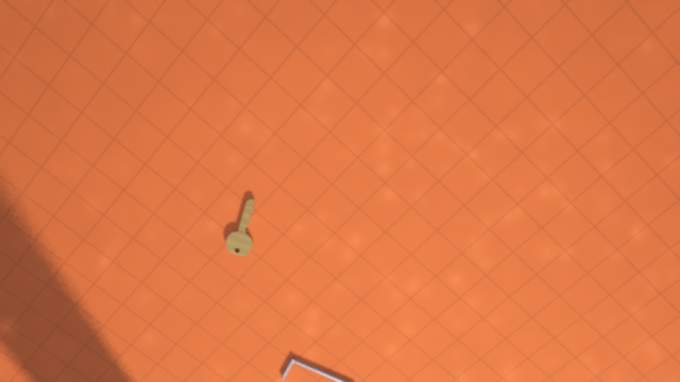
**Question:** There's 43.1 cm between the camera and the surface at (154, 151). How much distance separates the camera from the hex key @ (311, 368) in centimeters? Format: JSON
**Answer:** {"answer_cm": 49.8}

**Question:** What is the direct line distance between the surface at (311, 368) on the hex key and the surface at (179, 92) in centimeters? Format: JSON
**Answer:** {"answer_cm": 31.7}

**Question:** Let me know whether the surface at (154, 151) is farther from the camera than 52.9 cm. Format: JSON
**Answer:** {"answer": false}

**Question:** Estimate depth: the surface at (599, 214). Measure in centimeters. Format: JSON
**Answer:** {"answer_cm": 44}

